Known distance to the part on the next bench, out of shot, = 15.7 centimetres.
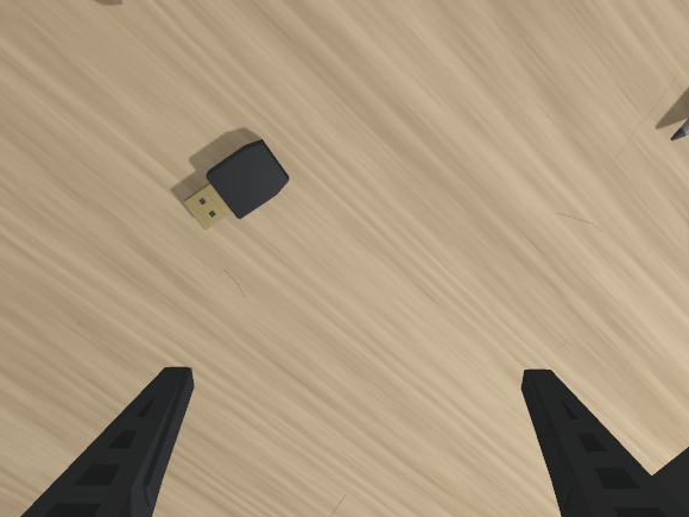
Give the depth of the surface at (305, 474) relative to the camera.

I'd estimate 26.8 centimetres.

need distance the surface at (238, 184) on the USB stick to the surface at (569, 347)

About 14.5 centimetres, straight-line.

